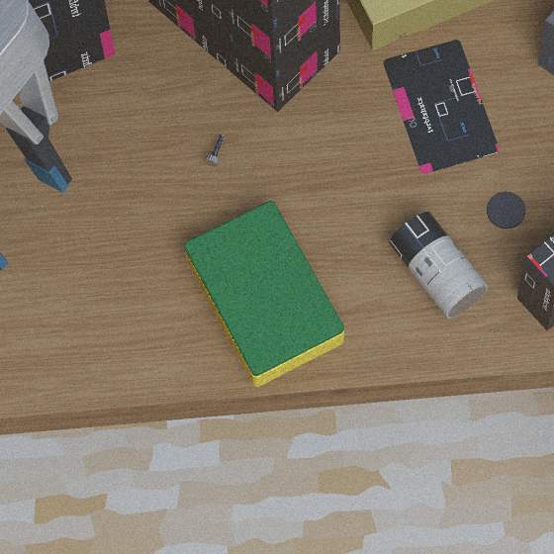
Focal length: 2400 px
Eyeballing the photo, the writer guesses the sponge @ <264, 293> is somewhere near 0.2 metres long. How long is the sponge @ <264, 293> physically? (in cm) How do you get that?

Depth ~ 150.0 cm
Endpoints: (226, 222), (302, 363)
Size in pixels = sqrt((302 - 226)**2 + (363 - 222)**2) = 160 px
Real size = depth * size in pixels / focal length = 150.0 * 160 / 2400 = 10.0 cm
